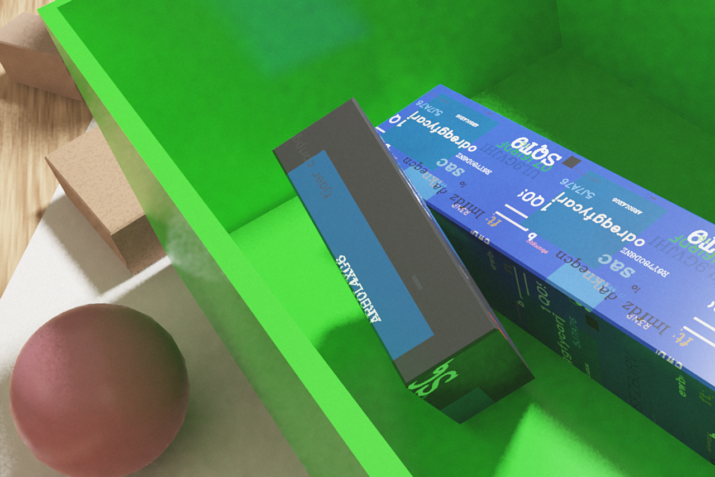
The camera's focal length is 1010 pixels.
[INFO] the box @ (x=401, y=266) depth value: 26.2 centimeters
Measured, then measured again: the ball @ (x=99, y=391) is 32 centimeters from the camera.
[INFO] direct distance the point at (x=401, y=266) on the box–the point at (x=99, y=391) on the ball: 11 centimeters
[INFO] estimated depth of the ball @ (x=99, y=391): 32 centimeters
